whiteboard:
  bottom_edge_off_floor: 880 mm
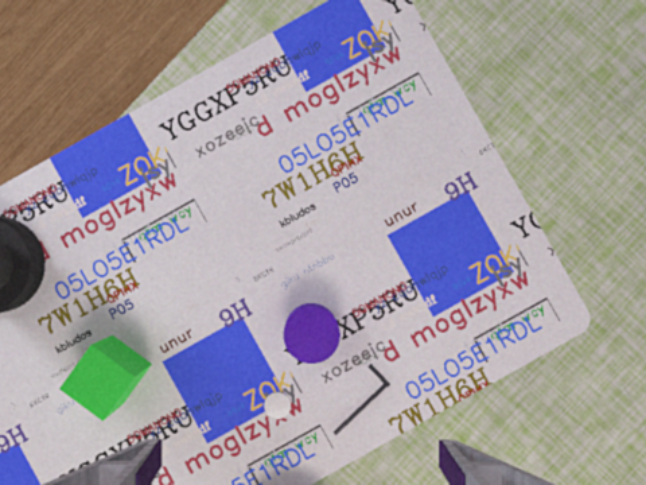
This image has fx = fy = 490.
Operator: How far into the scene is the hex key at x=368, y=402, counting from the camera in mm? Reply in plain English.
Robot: The depth of the hex key at x=368, y=402 is 451 mm.
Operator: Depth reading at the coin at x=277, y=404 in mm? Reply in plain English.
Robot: The scene depth at the coin at x=277, y=404 is 450 mm.
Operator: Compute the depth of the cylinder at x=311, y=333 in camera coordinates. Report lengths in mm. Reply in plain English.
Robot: Relative to the camera, the cylinder at x=311, y=333 sits at a depth of 424 mm.
